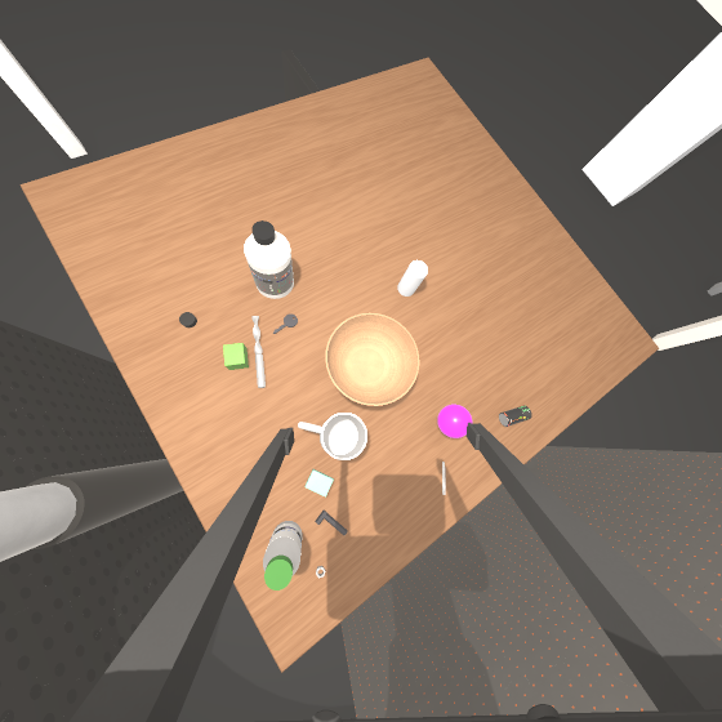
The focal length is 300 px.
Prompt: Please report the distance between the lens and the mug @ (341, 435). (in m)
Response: 0.507

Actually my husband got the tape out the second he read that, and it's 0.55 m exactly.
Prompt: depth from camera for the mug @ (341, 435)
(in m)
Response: 0.55

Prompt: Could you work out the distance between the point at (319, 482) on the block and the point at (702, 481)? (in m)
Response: 0.868

